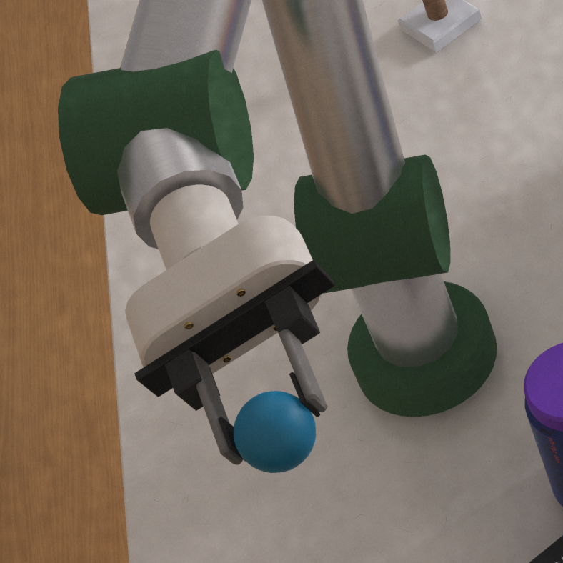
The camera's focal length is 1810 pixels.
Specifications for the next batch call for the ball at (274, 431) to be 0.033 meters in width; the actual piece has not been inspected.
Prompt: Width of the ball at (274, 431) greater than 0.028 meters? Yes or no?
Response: yes

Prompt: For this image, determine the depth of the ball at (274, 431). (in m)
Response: approx. 0.926 meters

